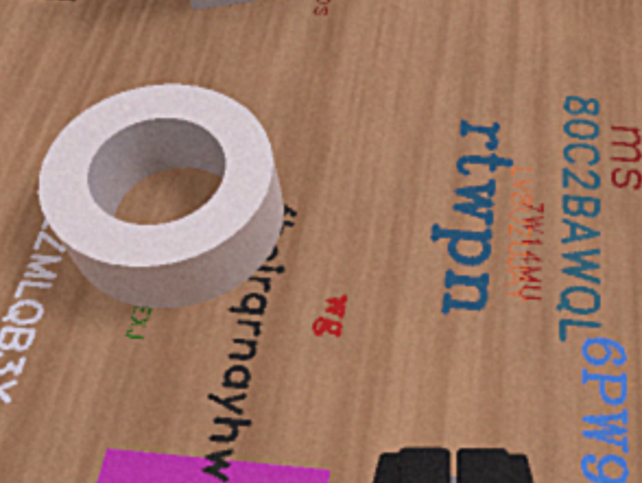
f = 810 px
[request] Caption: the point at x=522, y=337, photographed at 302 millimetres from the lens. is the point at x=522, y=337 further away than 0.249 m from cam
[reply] yes
